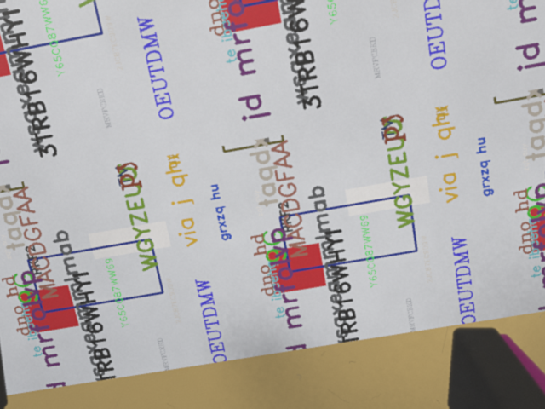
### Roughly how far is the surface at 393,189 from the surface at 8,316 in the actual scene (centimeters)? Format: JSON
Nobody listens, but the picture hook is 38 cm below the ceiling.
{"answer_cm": 14}

